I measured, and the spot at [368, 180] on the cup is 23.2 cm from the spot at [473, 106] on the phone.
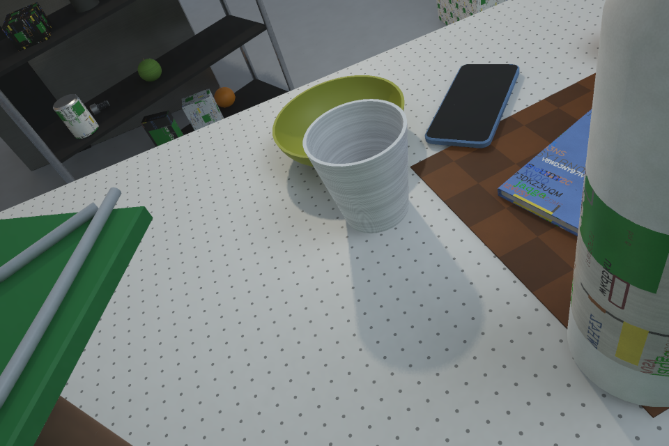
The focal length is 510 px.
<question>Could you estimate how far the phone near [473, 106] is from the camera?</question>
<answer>62.5 cm.</answer>
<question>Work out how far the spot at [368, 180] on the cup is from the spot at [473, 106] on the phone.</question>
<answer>23.2 cm.</answer>
